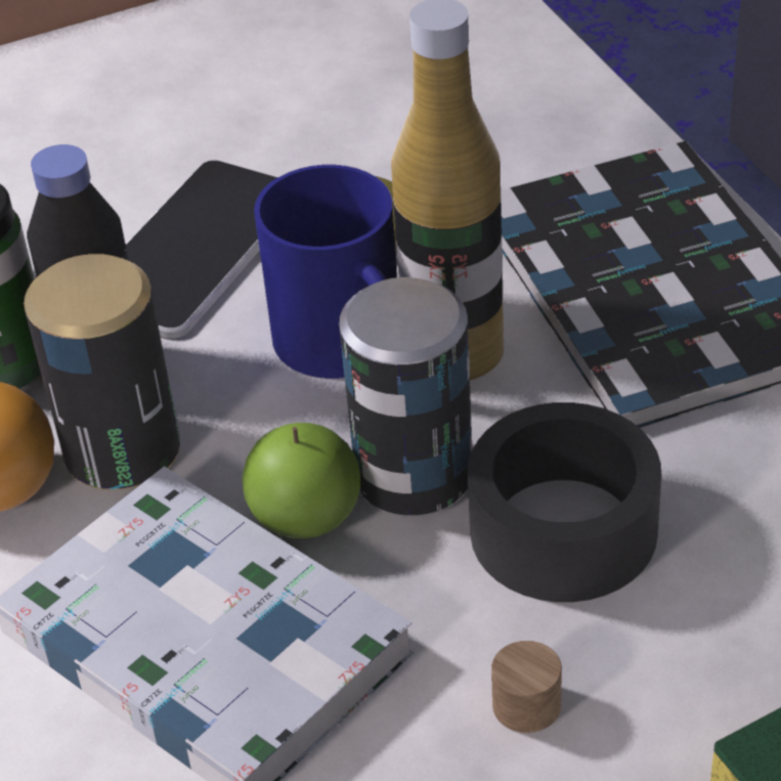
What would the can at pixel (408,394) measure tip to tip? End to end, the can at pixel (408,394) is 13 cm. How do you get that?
Real span = 13.0 cm (your figure)
Answer: 13.0 cm
